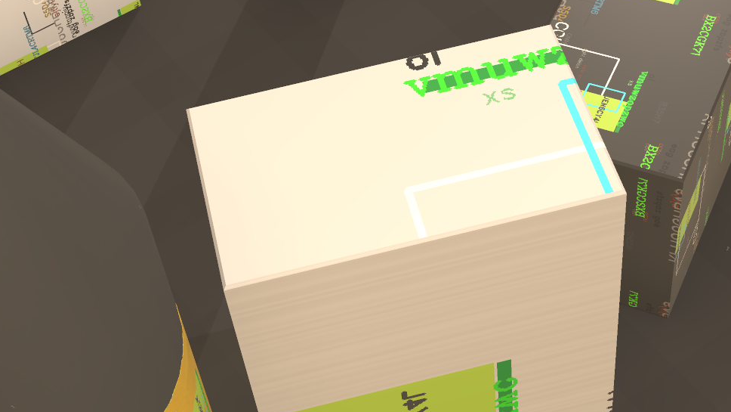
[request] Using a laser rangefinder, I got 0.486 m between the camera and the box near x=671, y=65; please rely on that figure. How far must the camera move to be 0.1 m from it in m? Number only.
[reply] 0.386
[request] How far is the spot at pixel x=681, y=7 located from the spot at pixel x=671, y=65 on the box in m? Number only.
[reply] 0.027
